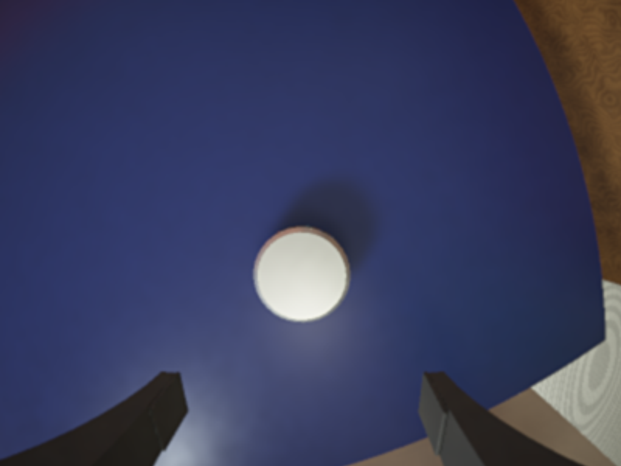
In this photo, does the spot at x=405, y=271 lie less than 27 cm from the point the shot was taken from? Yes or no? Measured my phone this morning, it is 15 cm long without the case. no
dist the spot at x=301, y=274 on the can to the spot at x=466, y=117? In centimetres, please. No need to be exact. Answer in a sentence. It's about 23 cm.
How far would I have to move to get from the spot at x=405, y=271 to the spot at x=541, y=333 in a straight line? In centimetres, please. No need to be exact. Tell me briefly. Estimated: 20 cm.
